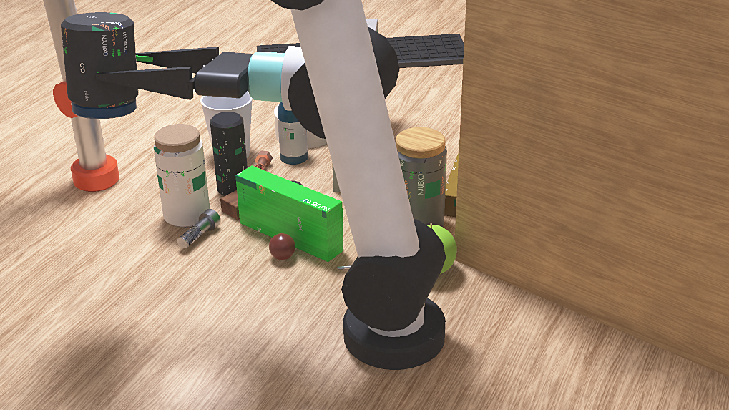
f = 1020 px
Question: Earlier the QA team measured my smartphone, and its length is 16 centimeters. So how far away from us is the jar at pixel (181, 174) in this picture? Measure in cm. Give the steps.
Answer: Physical size ≈ 16.0 cm
Endpoints: (174, 124), (189, 226)
Apparent size = √((189 - 174)² + (226 - 124)²) = 103 px
Depth = focal length × physical size / apparent size = 1020 × 16.0 / 103 = 158.4 cm
